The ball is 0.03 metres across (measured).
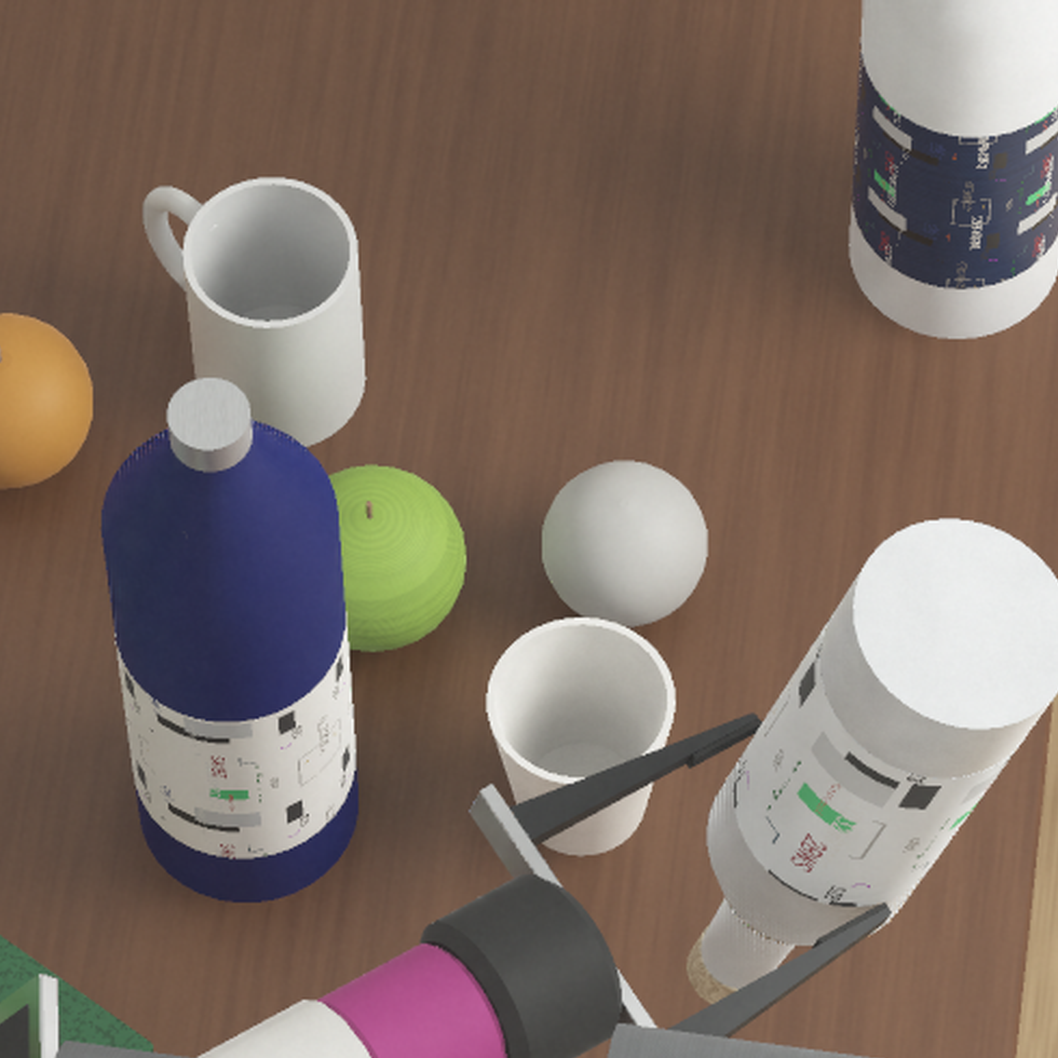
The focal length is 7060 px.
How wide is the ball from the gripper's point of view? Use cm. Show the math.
Physical size = 3.0 cm, as given
So the width is 3.0 cm.
